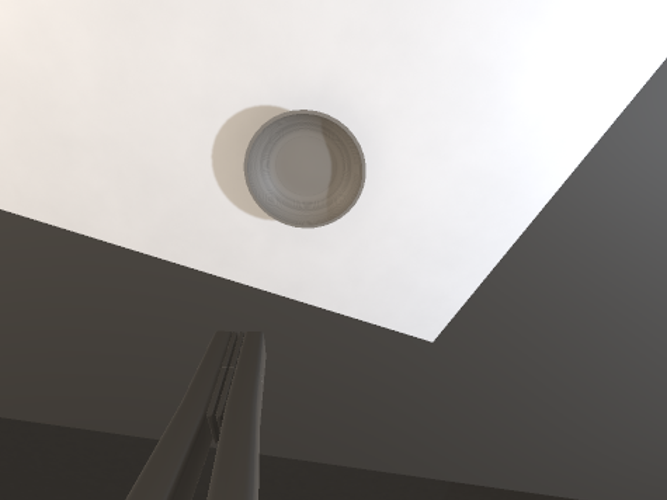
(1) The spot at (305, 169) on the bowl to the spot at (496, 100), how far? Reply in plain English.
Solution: 6.7 inches or so.
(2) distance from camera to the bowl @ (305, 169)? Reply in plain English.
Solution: Approximately 12 inches.
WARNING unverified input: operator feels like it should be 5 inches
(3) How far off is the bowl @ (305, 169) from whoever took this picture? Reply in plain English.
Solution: The camera is 12 inches from the bowl @ (305, 169).
